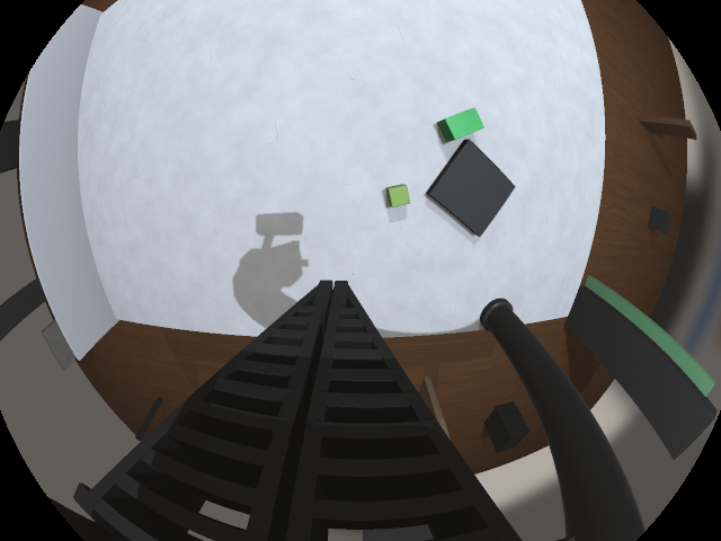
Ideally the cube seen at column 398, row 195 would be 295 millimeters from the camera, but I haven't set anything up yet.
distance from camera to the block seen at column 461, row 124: 322 millimeters
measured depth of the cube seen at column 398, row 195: 379 millimeters
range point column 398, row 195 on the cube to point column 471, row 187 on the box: 140 millimeters
